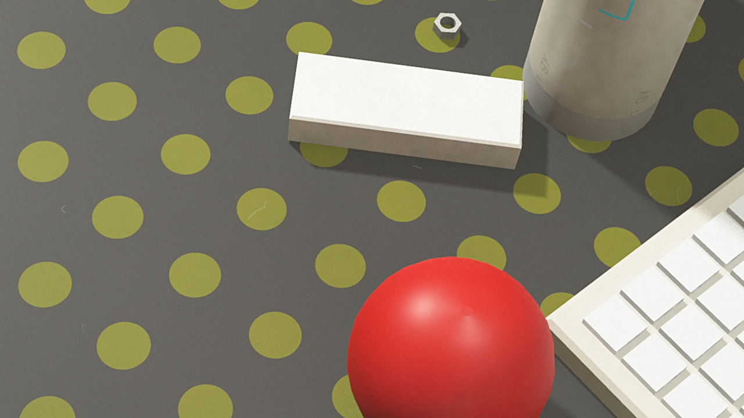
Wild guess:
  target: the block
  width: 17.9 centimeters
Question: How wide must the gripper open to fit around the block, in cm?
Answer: 3.4

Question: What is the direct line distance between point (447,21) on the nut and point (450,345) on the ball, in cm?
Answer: 19

